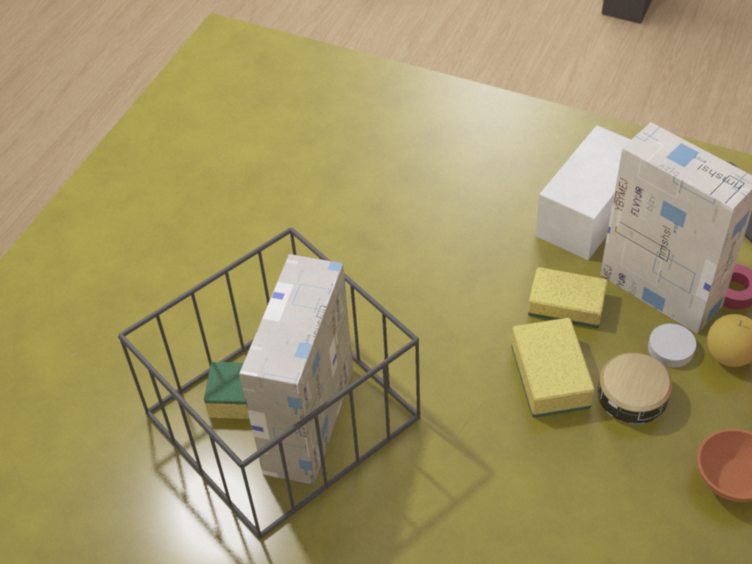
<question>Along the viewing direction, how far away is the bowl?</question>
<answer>1.31 m</answer>
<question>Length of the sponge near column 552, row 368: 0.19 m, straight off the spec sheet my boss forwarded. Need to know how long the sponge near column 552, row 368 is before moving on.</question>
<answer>0.19 m</answer>
